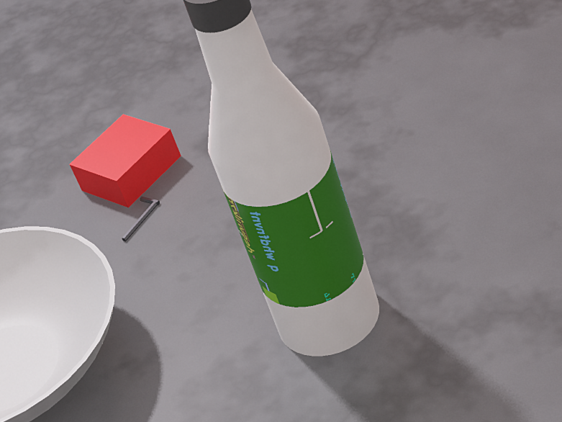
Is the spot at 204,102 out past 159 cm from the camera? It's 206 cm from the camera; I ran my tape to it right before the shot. yes
